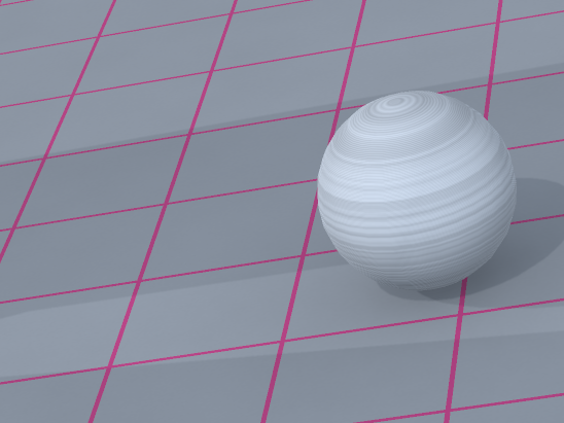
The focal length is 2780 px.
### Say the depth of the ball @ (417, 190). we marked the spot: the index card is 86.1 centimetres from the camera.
around 53.5 centimetres

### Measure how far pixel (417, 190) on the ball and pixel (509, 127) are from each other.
around 8.9 centimetres

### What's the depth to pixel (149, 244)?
around 60.9 centimetres

